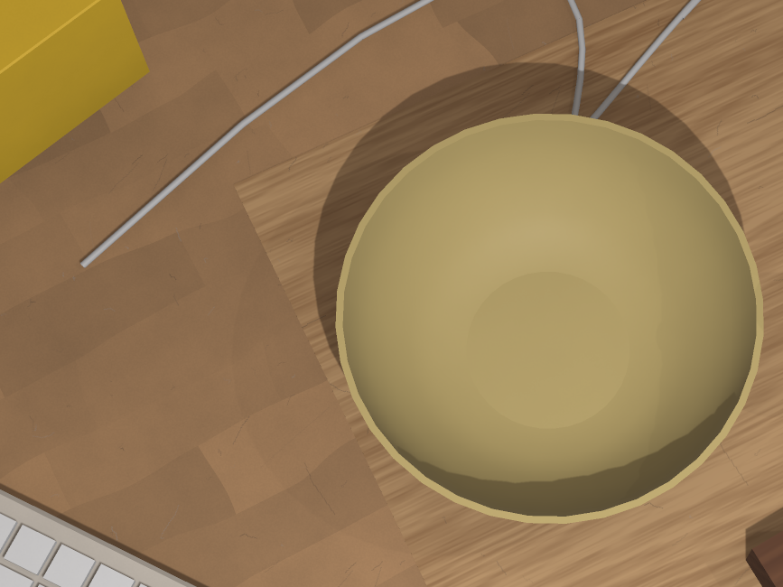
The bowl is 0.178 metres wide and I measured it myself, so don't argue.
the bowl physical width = 0.178 metres.
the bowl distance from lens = 0.953 metres.
